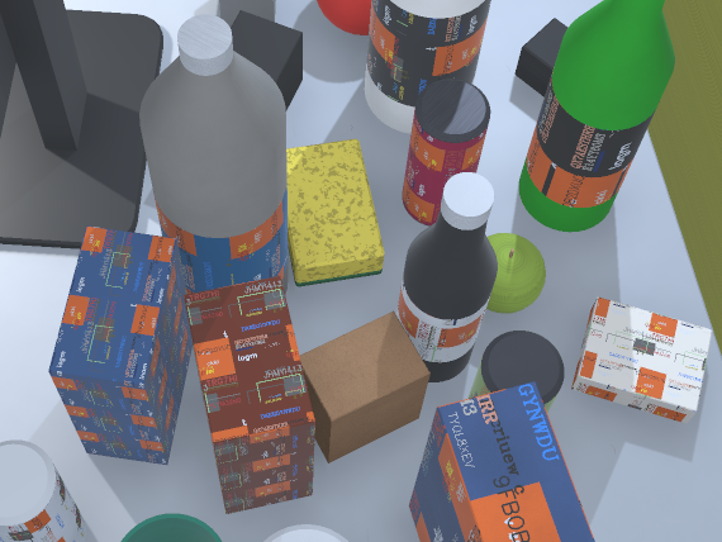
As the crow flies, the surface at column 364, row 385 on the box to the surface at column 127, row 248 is 179 millimetres.
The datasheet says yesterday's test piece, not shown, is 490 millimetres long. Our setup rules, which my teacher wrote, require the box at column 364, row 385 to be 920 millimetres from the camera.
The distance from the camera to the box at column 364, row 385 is 851 millimetres.
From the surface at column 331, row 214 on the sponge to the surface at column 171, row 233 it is 164 millimetres.
